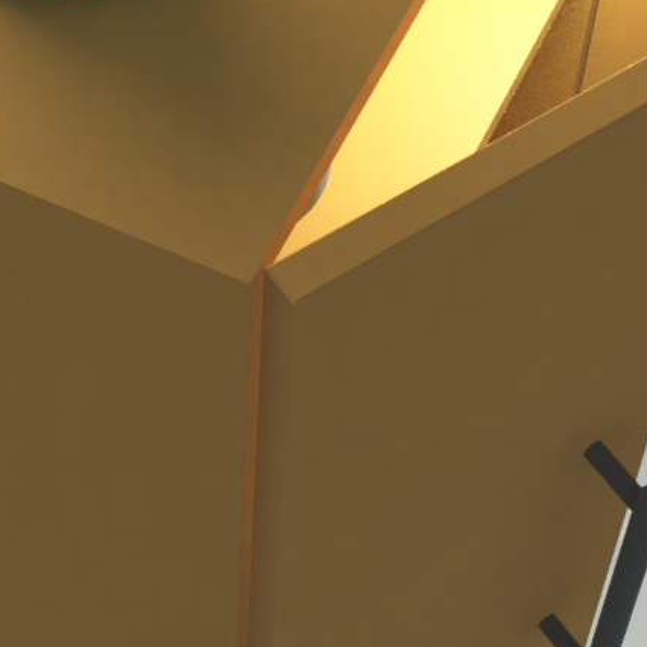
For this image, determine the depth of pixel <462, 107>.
0.899 meters
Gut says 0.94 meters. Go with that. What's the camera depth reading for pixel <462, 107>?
0.899 meters
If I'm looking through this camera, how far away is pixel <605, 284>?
0.757 meters
